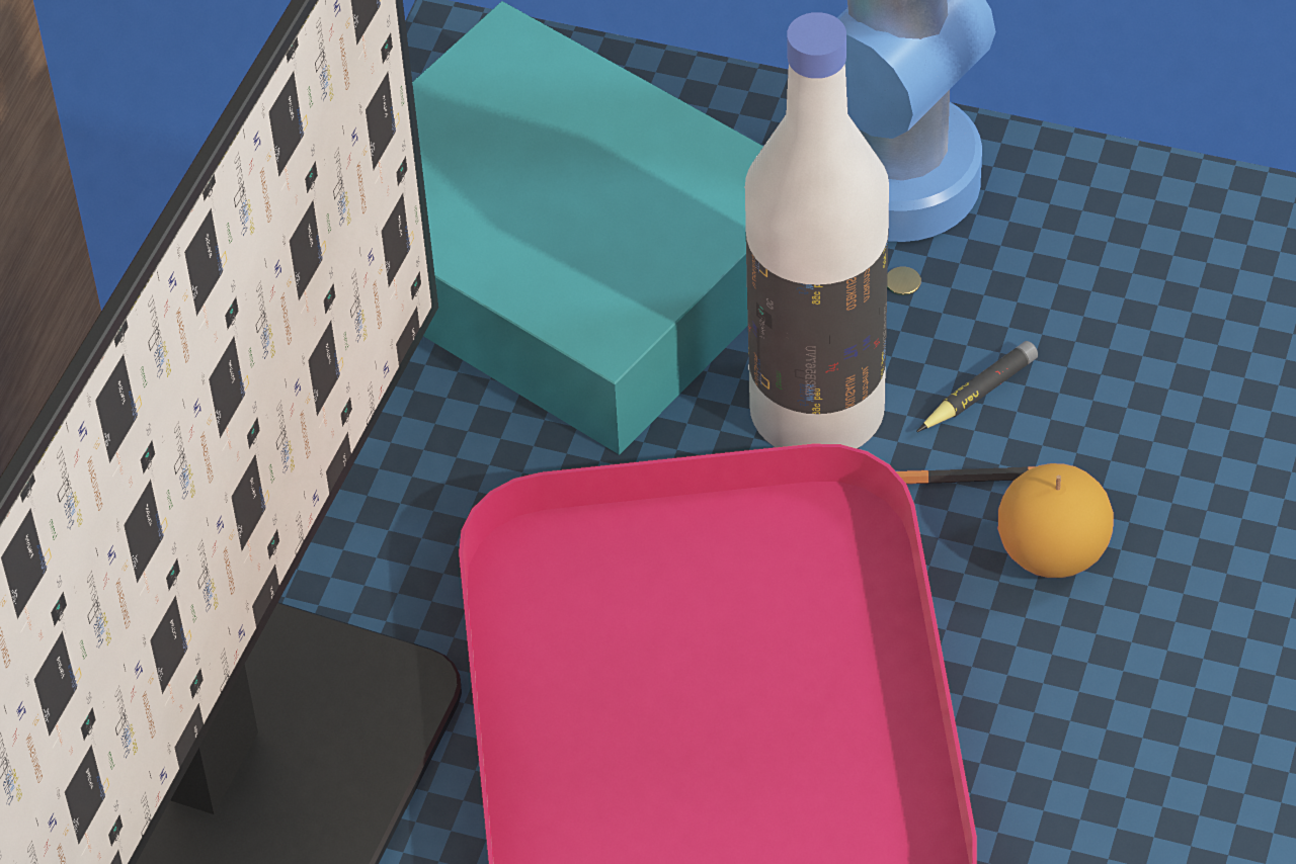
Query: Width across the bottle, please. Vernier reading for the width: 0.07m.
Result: It's 0.07m.
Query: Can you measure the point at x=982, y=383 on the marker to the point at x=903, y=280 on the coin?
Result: 0.09m
